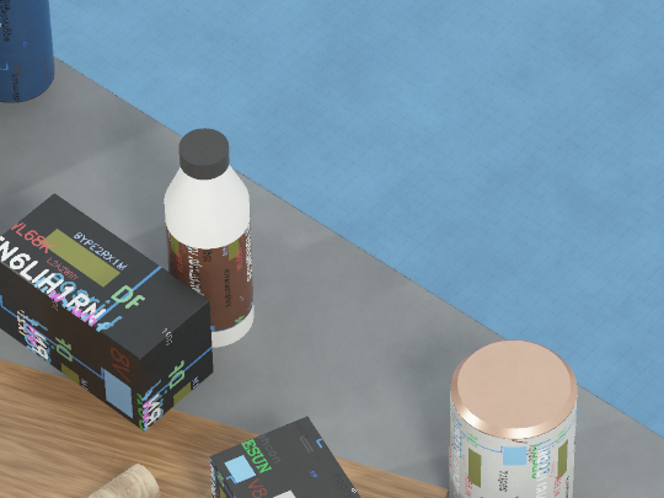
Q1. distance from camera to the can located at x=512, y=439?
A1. 2.52 meters

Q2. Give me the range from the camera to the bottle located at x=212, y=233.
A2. 2.62 meters

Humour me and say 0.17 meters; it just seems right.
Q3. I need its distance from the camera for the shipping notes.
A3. 2.62 meters

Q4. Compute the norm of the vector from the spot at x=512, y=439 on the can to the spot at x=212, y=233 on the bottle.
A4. 0.24 meters

